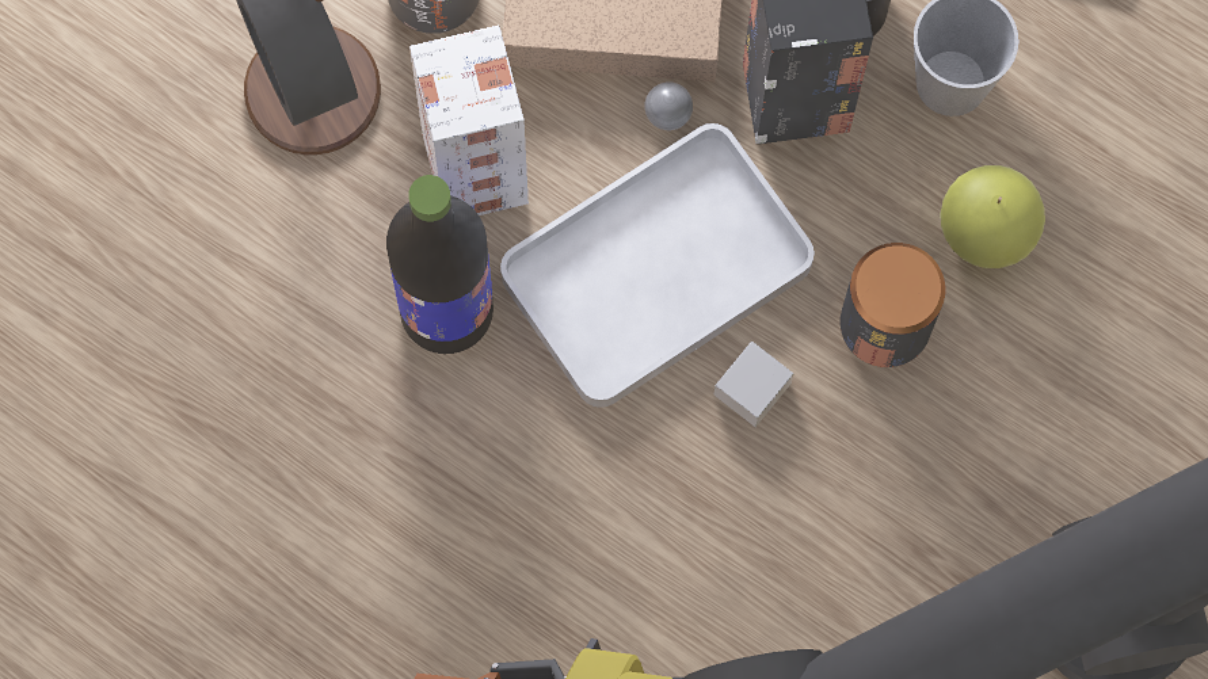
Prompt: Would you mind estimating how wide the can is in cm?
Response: roughly 7 cm

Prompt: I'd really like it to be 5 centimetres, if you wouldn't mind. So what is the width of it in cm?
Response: roughly 7 cm

